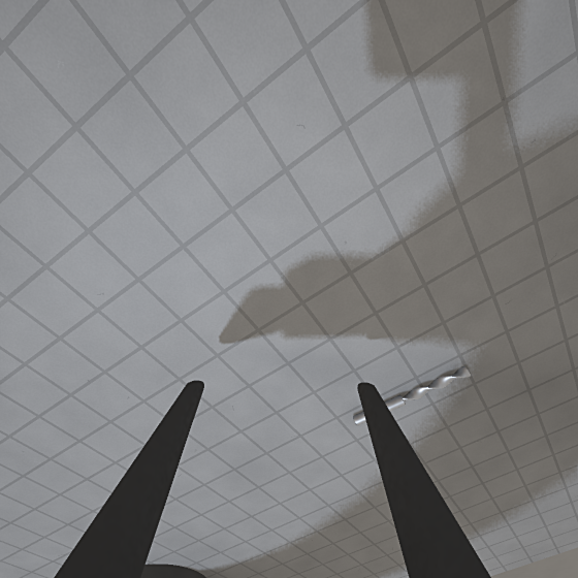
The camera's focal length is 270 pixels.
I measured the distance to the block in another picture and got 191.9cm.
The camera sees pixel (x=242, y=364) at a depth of 14.4cm.
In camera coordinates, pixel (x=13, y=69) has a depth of 8.8cm.
